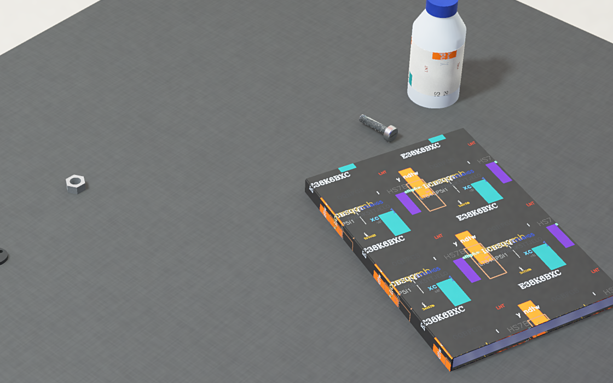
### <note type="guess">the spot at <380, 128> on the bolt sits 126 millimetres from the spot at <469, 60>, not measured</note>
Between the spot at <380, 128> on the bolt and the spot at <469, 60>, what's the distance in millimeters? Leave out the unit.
161

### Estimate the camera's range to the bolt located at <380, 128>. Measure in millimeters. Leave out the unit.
1387

